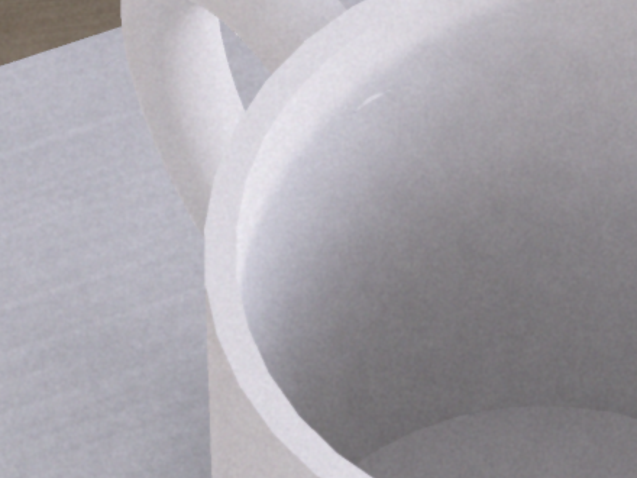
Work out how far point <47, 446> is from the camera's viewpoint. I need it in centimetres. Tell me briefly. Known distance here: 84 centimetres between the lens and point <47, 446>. 84 centimetres.
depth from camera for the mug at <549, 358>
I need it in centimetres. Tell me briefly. 82.8 centimetres from the camera.
